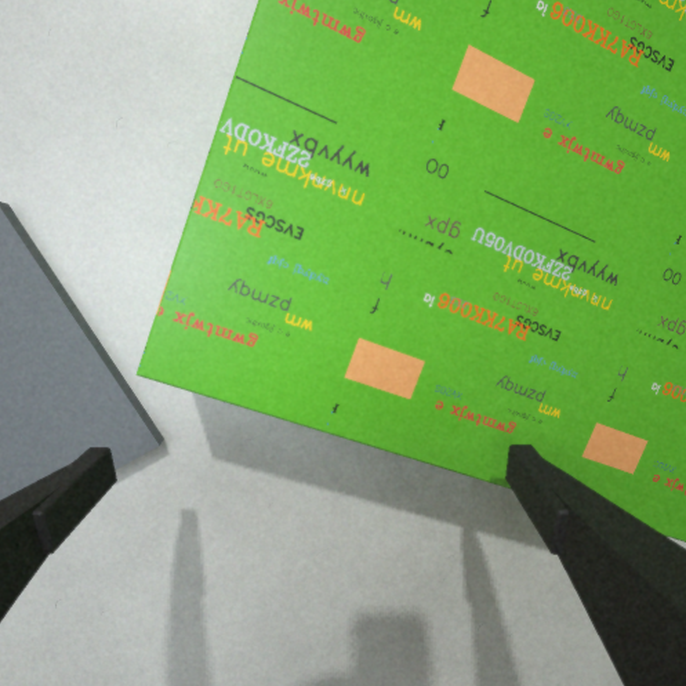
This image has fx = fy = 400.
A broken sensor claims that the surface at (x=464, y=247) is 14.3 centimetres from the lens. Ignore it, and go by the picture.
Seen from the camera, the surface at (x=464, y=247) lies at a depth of 11.8 centimetres.
